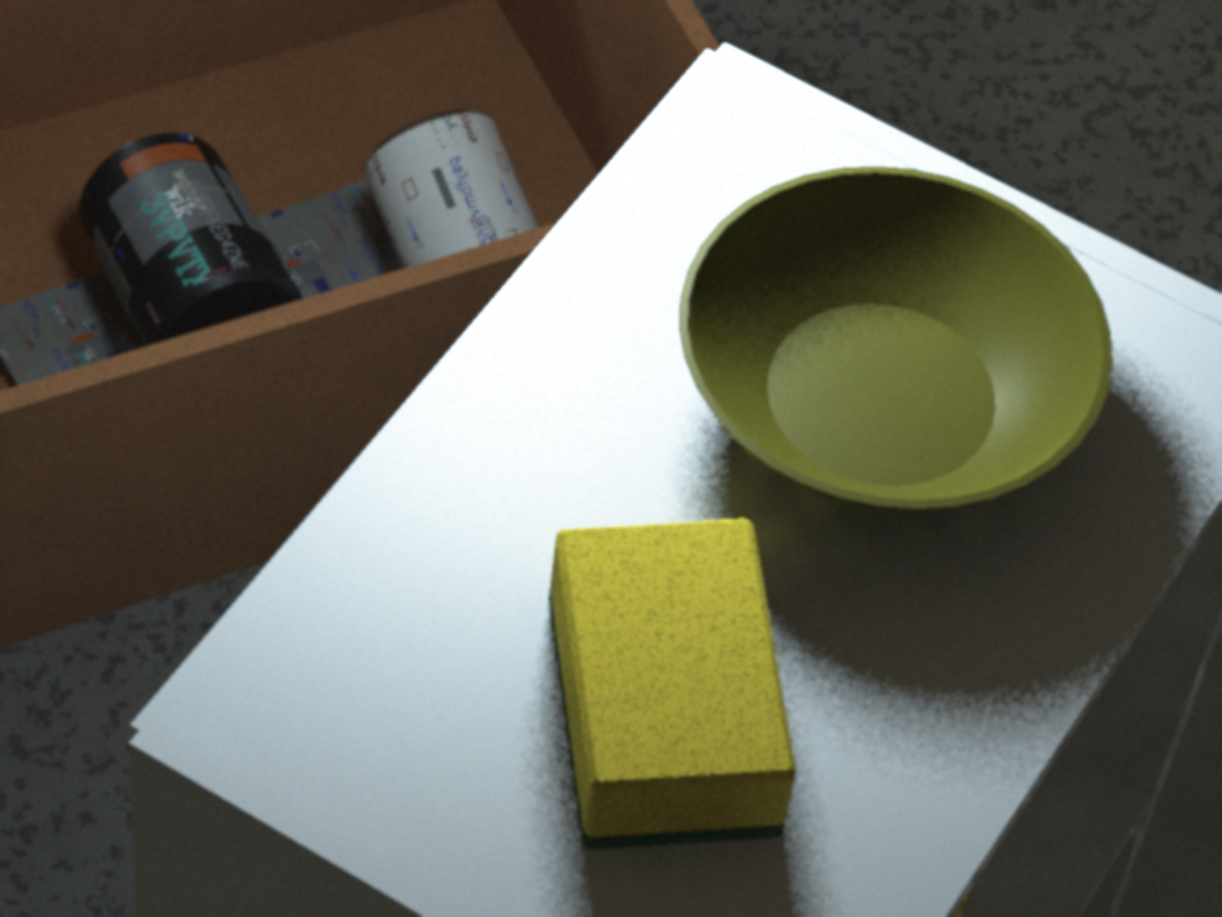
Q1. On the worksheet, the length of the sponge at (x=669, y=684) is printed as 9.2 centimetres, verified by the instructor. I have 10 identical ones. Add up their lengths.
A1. 92 centimetres

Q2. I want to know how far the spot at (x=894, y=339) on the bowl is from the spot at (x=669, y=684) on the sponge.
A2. ~17.1 centimetres

